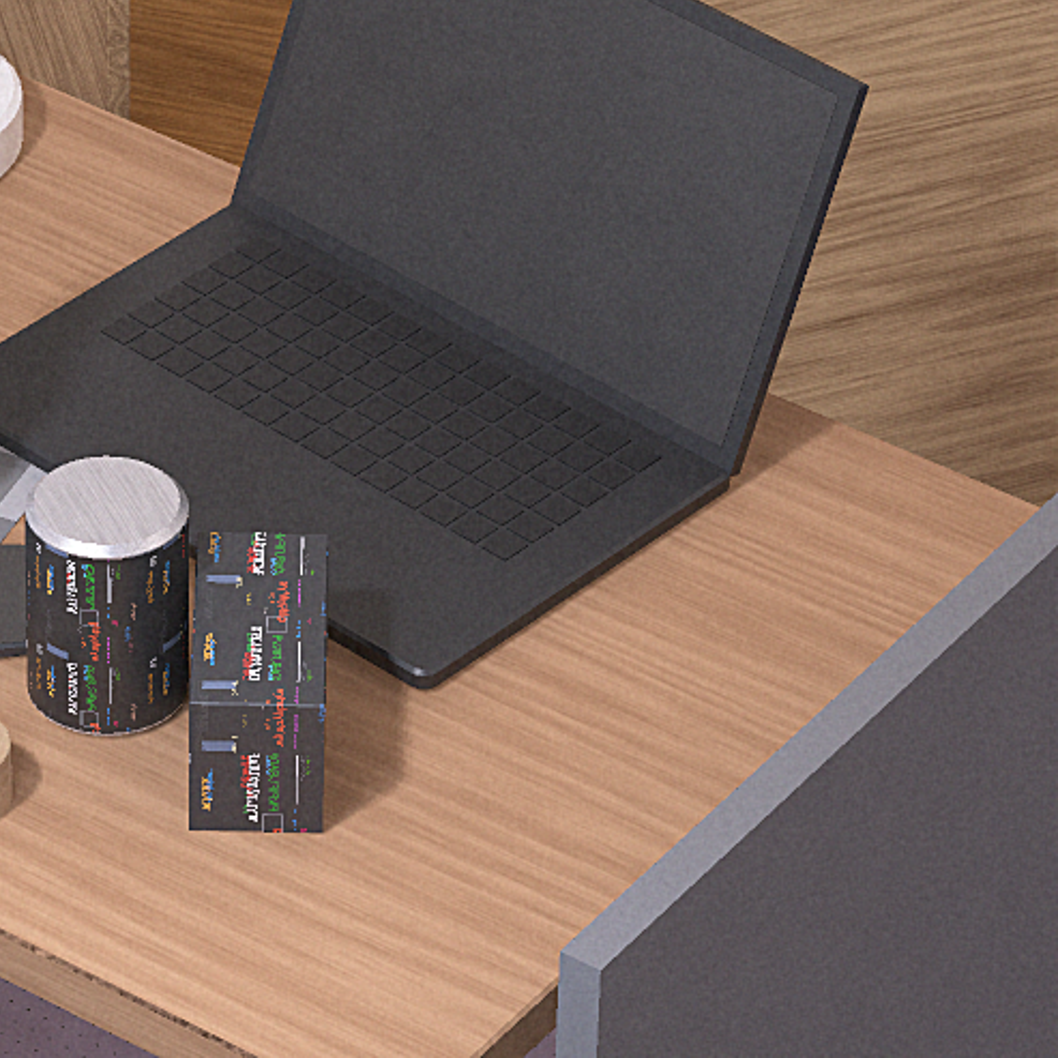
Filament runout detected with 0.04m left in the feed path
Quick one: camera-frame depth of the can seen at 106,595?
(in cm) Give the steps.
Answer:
Real size ≈ 12.6 cm
Edges: (106, 458), (106, 735)
Size in the image = 735 − 458 = 277 px
Focal length ≈ 7460 px
Depth = focal length × real size / size in the image = 7460 × 12.6 / 277 = 339.3 cm
